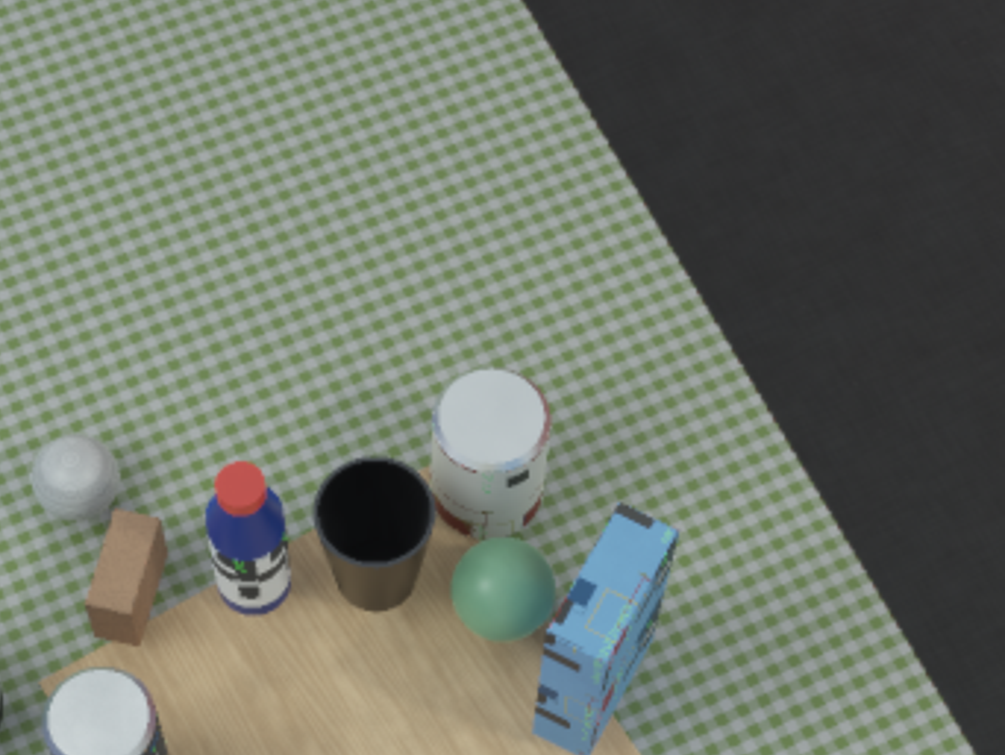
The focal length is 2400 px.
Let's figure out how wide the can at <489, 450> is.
7 cm
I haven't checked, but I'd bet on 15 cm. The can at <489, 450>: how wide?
7 cm
